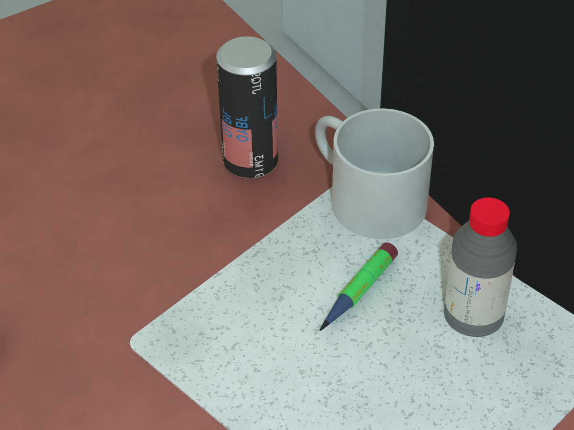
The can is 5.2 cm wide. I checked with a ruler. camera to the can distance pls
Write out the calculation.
True span ≈ 5.2 cm (given)
Edge pixels: (219, 108), (277, 106)
Span in pixels = √((277 - 219)² + (108 - 106)²) = 58 px
Focal length ≈ 1230 px
Depth = focal length · true span / span in pixels = 1230 · 5.2 / 58 = 110.3 cm
